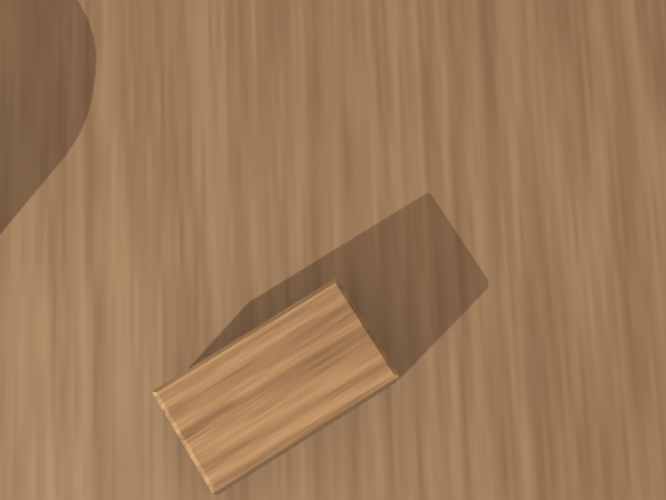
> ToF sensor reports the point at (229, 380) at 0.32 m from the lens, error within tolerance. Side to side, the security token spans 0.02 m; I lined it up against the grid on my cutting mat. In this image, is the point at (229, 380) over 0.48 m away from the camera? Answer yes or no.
no
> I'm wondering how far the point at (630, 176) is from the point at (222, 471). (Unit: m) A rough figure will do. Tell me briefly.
It comes to 0.14 m.
